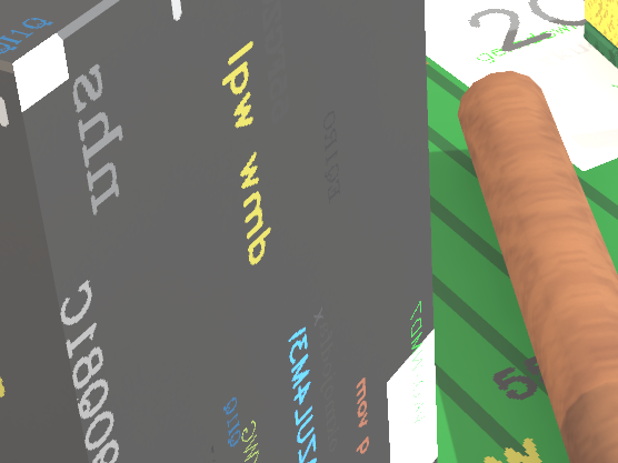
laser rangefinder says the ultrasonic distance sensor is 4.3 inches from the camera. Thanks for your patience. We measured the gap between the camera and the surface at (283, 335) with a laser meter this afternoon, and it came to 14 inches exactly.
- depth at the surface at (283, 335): 14 inches
